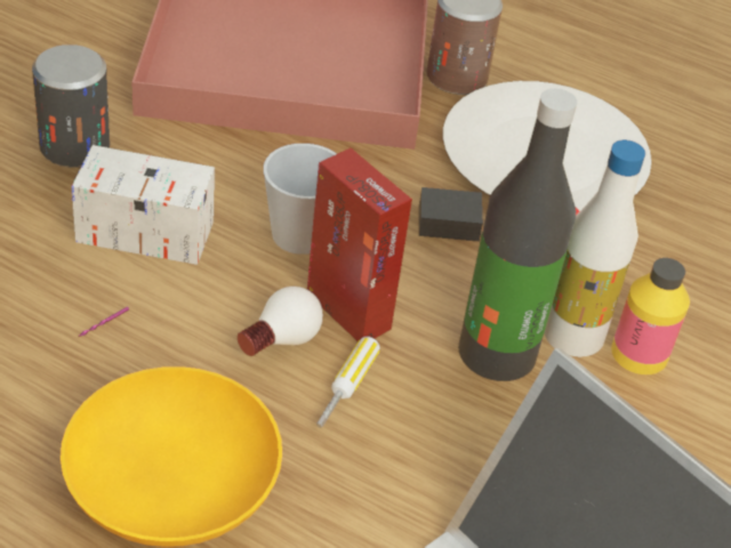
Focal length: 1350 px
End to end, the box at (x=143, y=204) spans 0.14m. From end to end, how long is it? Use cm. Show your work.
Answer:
Physical size = 14.0 cm (your figure)
There's nothing to calculate: the length is 14.0 cm.
